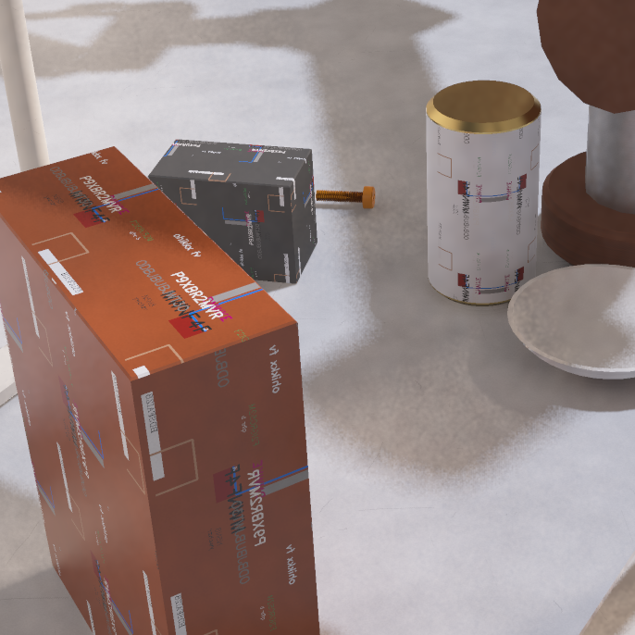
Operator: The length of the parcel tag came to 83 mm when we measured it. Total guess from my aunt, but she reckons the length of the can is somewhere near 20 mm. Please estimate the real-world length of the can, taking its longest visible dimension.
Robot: 133 mm.
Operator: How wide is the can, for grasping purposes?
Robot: 65 mm.
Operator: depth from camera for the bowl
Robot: 835 mm.
